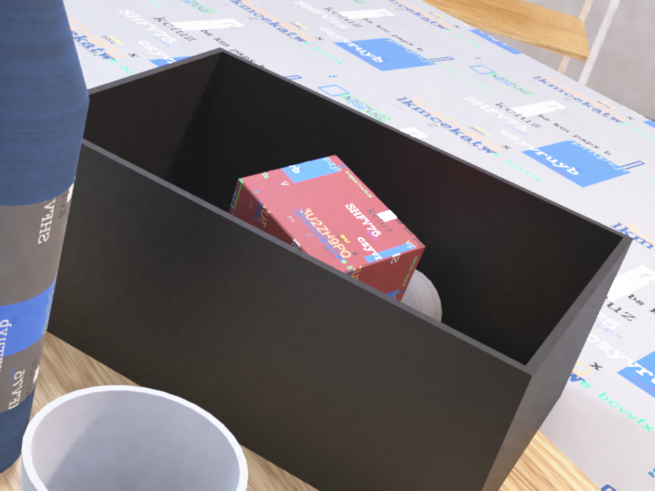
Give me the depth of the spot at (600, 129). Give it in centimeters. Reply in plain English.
The camera is separated from the spot at (600, 129) by 122.3 centimeters.
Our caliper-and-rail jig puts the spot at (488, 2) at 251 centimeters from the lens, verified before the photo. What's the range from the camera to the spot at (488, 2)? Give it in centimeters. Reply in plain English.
The spot at (488, 2) has a depth from the camera of 251 centimeters.
